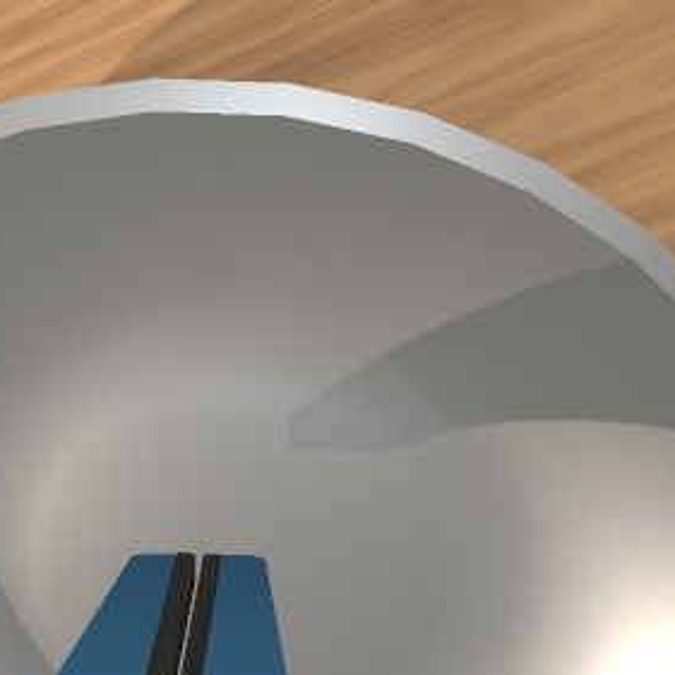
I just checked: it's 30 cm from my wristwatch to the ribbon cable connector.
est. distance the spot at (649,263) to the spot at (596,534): 5 cm
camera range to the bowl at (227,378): 9 cm
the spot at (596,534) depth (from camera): 10 cm
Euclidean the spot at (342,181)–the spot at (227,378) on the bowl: 4 cm
